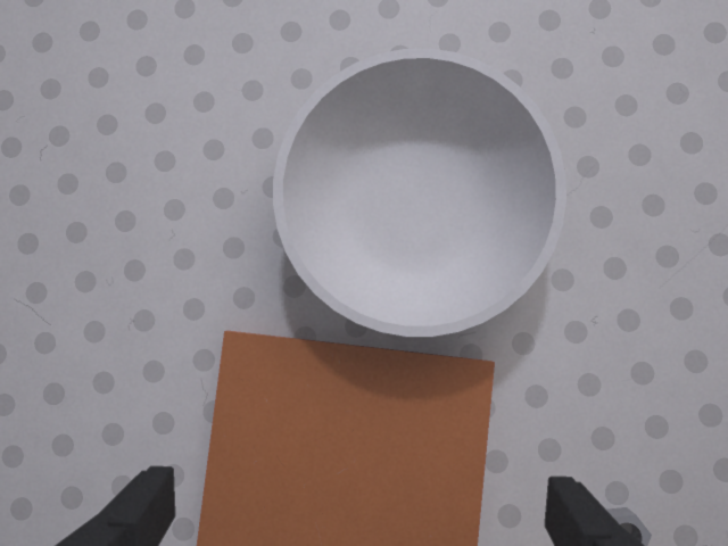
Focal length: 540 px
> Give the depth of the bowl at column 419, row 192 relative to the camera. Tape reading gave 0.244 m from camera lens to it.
0.244 m
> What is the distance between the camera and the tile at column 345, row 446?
about 0.236 m
